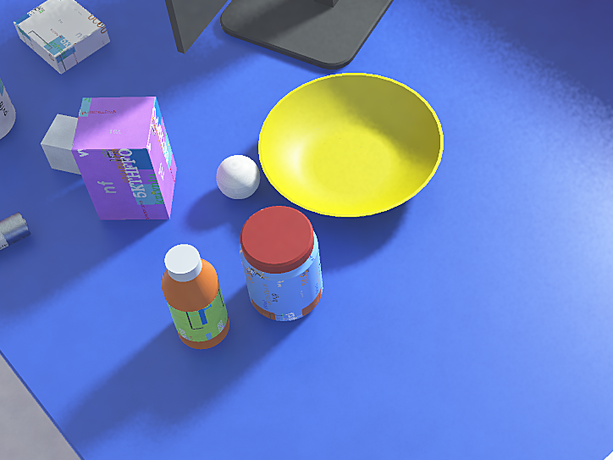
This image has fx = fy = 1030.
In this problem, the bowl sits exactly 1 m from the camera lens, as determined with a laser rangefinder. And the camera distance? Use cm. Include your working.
Distance from the camera ≈ 100.0 cm (your figure)
No estimate is needed, so the answer is 100.0 cm.
